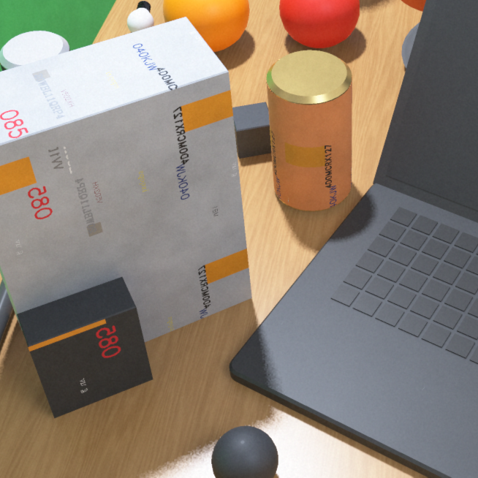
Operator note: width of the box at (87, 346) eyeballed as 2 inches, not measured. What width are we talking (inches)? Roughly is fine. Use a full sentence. The span of the box at (87, 346) from edge to edge is 3 inches.
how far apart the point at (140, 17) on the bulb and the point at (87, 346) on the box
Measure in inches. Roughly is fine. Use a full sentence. Between the point at (140, 17) on the bulb and the point at (87, 346) on the box, the distance is 17 inches.
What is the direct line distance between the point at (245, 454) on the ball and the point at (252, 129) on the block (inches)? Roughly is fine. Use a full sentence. In the real scene, the point at (245, 454) on the ball and the point at (252, 129) on the block are separated by 13 inches, point to point.
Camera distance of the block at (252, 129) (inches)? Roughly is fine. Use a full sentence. The camera is separated from the block at (252, 129) by 33 inches.
